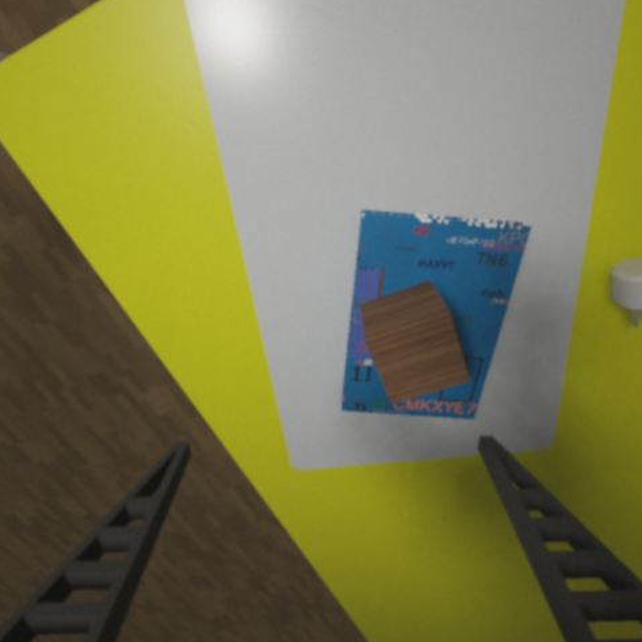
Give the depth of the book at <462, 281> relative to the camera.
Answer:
27.8 centimeters
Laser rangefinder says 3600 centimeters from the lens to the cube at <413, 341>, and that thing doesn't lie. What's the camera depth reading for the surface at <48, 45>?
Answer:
23.5 centimeters
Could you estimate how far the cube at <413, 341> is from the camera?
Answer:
About 24 centimeters, going by the photo. Is 3600 centimeters a typo?
